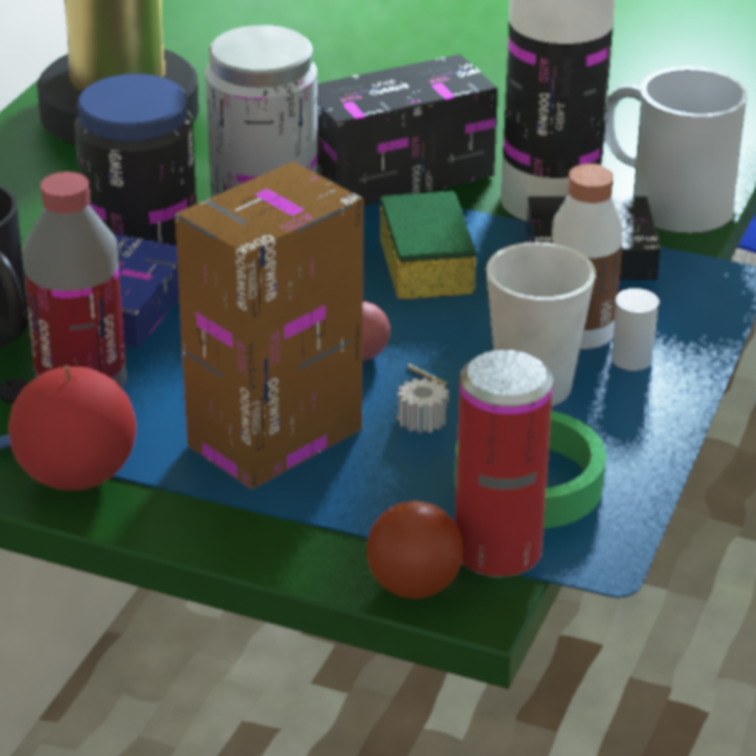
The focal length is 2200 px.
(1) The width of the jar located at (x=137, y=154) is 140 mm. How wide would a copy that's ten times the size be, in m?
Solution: 1.4m
